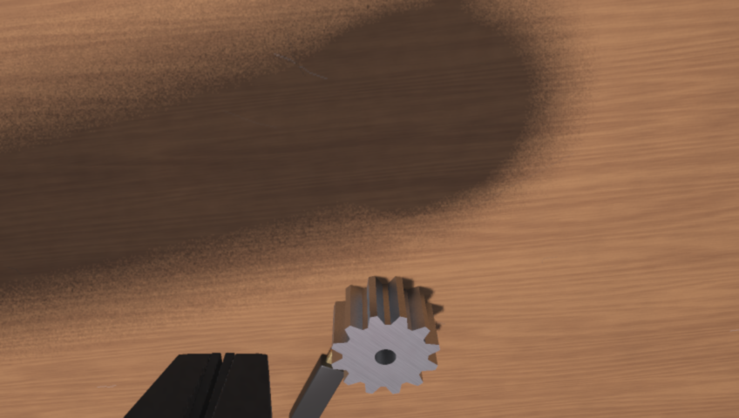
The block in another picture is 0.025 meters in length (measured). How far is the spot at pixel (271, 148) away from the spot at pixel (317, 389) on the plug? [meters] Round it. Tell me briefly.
About 0.11 meters, straight-line.

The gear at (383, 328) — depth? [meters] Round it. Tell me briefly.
I'd say 0.19 meters.

